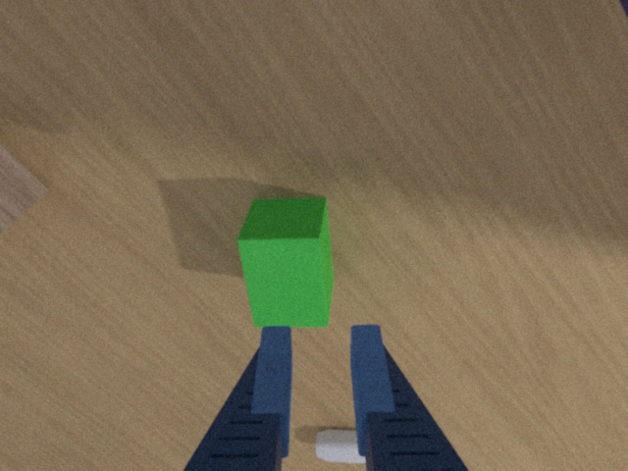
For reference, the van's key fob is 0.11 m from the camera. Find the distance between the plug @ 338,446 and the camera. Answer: 0.295 m
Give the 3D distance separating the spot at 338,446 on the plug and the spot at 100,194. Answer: 0.18 m
